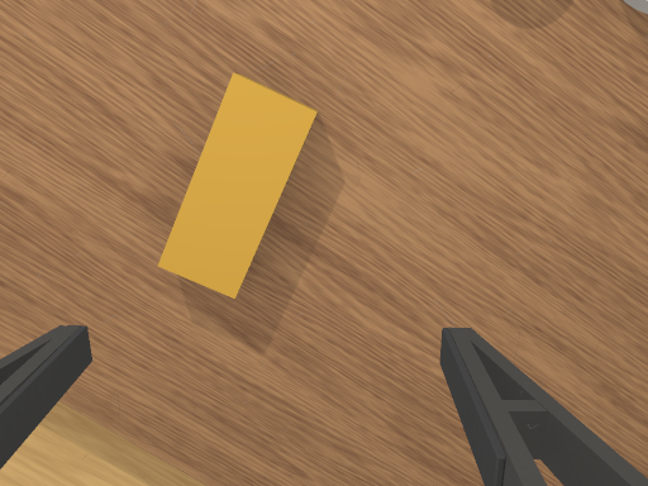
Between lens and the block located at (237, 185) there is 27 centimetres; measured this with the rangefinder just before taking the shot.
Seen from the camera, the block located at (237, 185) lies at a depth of 27 centimetres.
